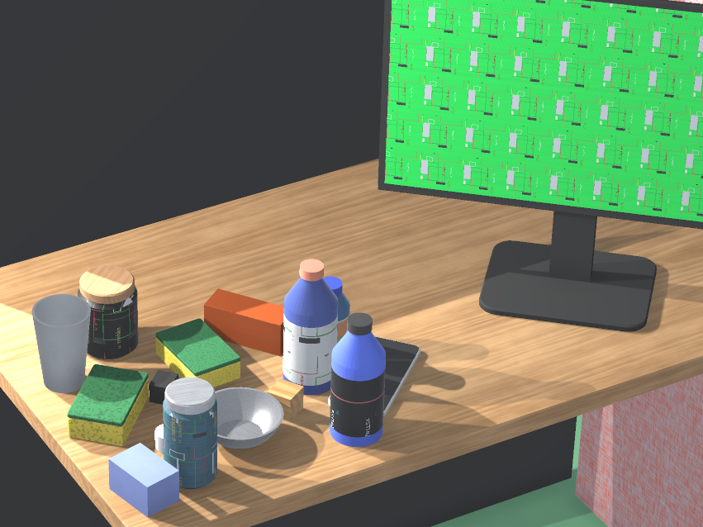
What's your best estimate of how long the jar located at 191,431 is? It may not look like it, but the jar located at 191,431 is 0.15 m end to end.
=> The span of the jar located at 191,431 along its longest direction is 0.15 m.
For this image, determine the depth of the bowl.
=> The distance from the camera to the bowl is 3.93 m.
